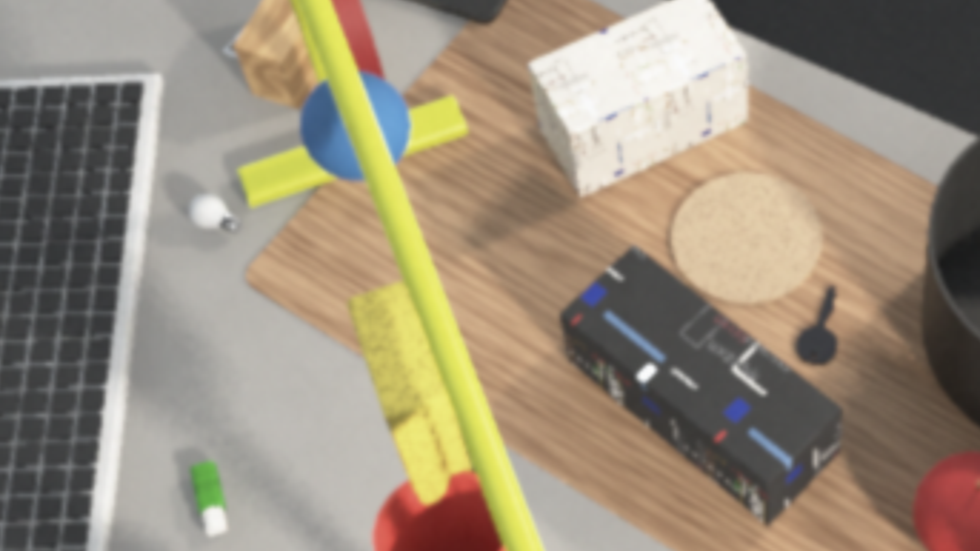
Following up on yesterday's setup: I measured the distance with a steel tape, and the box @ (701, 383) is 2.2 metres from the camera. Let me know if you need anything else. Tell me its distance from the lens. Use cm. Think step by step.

Depth = 220.0 cm (given)
There's nothing to calculate: the depth is 220.0 cm.
